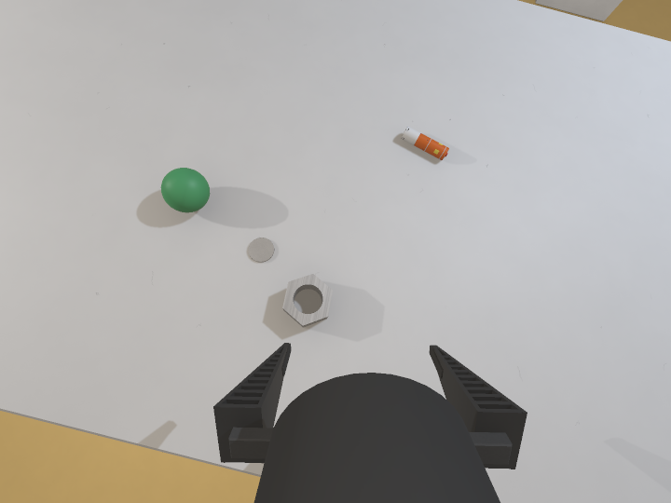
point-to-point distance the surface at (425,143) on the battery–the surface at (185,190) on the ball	238 millimeters
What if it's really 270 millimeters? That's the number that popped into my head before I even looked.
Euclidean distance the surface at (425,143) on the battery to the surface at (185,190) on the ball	238 millimeters
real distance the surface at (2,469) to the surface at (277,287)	1348 millimeters
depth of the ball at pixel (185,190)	268 millimeters
